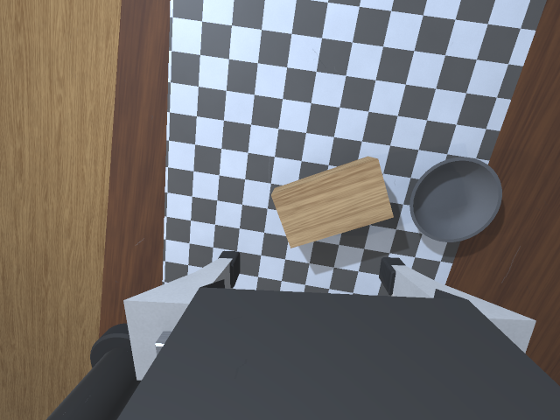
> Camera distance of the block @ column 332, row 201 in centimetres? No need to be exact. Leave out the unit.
23
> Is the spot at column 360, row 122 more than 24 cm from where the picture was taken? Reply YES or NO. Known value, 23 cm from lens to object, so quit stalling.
NO.
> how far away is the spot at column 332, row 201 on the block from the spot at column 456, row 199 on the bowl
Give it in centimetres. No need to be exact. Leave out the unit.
12
